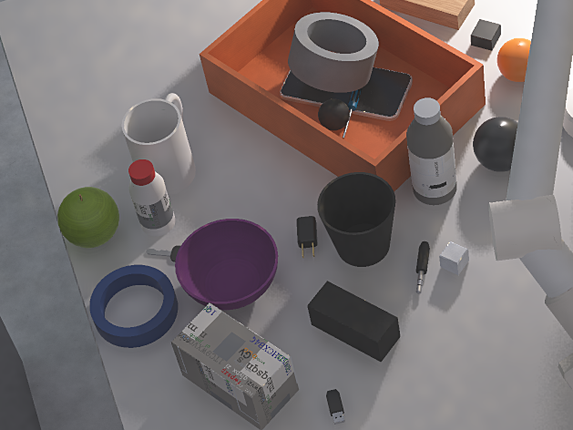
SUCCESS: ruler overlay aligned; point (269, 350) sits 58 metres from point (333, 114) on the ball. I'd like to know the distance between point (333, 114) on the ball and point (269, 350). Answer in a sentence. 58 metres can't be right. It looks like about 0.36 metres.
